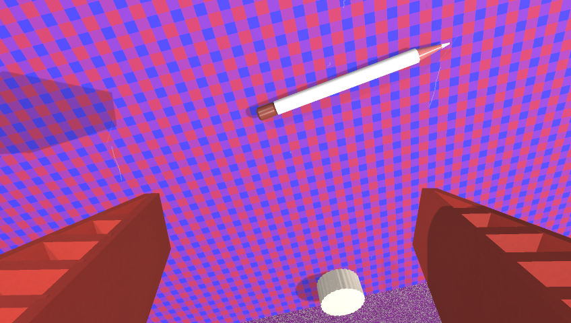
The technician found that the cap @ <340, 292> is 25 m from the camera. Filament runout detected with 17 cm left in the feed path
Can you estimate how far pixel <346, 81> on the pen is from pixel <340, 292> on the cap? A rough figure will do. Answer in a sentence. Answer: I get 15 cm.
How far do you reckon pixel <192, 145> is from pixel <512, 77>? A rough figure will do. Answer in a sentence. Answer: It's about 18 cm.
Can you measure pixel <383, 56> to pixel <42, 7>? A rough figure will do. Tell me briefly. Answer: Straight line: 15 cm.
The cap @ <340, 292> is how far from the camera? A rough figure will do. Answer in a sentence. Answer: That 25 m doesn't fit this picture. I'd estimate 25 cm.
